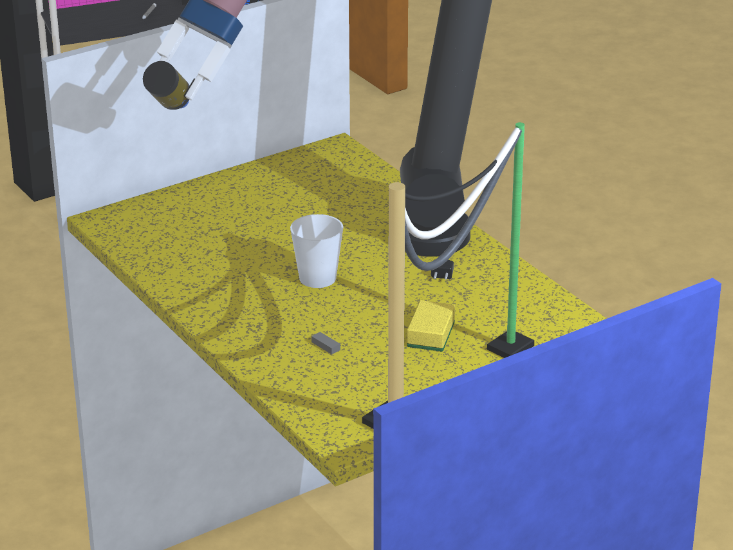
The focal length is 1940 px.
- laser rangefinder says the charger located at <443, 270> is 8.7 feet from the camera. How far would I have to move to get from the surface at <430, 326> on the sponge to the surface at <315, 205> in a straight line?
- 1.3 feet
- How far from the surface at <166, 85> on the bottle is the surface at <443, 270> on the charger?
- 1.5 feet
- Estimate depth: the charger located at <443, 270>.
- 8.7 feet
